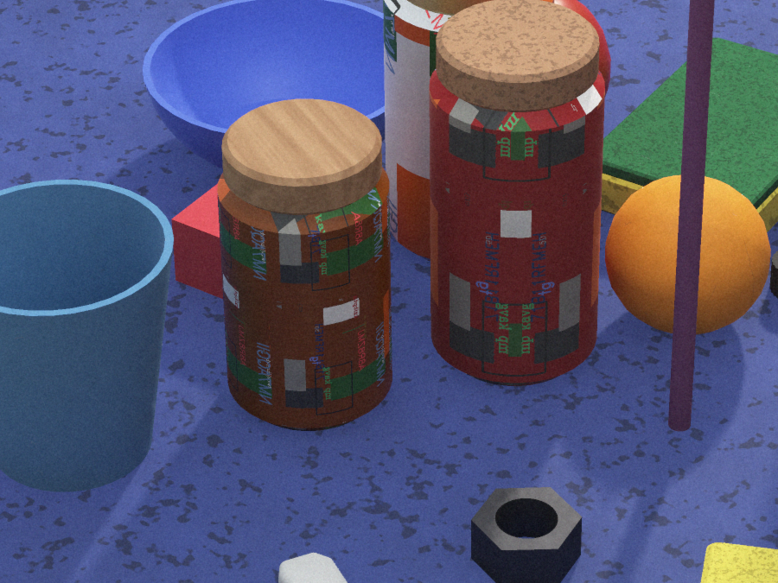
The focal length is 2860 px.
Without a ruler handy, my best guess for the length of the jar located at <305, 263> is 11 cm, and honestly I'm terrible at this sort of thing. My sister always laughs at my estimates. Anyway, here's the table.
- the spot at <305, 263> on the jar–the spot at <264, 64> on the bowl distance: 24.8 cm
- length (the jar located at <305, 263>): 11.8 cm
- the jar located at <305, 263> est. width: 5.9 cm
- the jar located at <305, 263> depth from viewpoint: 98.1 cm
